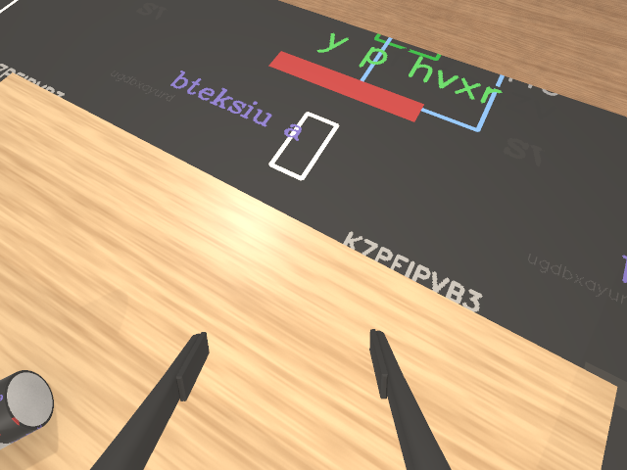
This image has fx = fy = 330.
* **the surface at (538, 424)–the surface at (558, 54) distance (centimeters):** 169.1
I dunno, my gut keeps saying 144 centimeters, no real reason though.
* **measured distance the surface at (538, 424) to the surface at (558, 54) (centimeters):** 169.1
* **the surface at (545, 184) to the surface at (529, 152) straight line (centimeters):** 3
